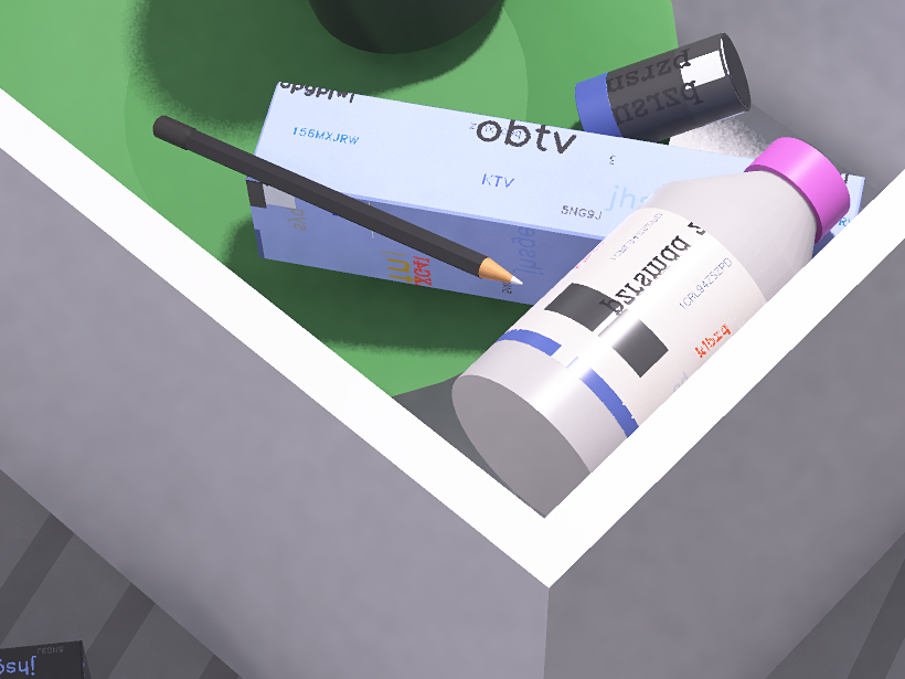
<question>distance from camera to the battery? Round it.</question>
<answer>approximately 89 centimetres</answer>
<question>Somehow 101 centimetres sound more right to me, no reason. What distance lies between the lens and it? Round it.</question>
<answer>approximately 89 centimetres</answer>
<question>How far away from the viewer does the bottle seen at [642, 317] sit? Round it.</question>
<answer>approximately 78 centimetres</answer>
